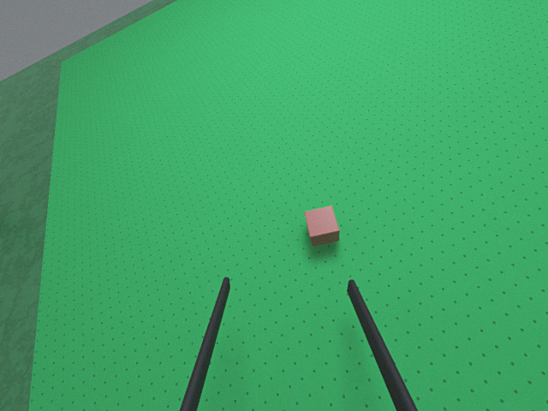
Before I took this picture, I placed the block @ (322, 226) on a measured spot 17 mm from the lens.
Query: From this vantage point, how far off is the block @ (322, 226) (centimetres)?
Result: That 17 mm doesn't fit this picture. I'd estimate 17.4 cm.
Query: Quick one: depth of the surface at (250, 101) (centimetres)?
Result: Approx. 30.6 cm.
